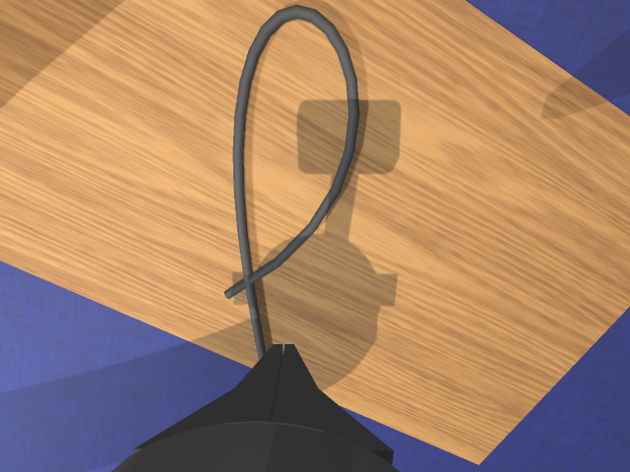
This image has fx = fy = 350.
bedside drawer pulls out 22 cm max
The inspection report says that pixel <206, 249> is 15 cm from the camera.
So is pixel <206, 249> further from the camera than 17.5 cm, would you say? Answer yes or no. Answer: no
